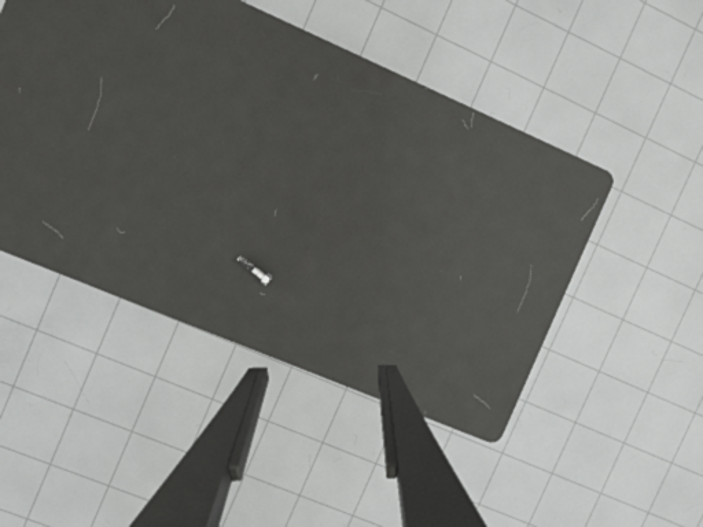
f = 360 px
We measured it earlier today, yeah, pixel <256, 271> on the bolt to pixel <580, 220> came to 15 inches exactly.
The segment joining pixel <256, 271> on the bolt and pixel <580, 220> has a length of 15 inches.
